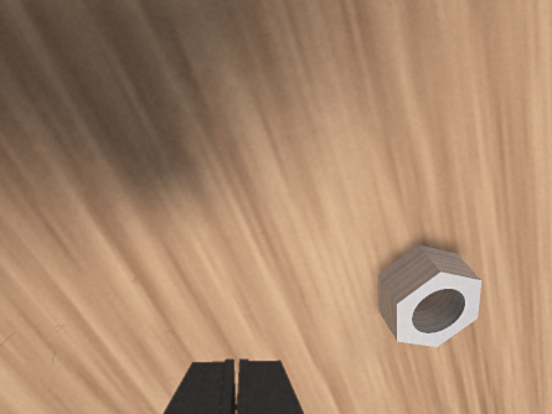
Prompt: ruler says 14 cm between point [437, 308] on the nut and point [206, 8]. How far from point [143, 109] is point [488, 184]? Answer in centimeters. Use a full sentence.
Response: A straight line from point [488, 184] to point [143, 109] would be 12.2 cm long.

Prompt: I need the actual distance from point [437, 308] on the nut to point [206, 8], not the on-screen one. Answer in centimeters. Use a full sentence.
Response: As the crow flies, point [437, 308] on the nut to point [206, 8] is 14 cm.

